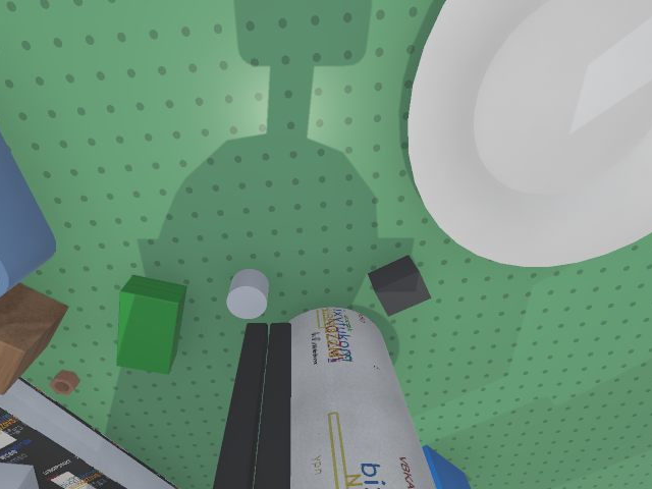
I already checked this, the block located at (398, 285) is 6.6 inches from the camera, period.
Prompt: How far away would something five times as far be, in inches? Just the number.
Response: 33

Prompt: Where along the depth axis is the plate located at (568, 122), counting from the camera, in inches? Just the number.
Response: 6

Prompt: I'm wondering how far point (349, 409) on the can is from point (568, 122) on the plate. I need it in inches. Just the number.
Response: 5.9

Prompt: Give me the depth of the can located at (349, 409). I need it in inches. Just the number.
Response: 5.1

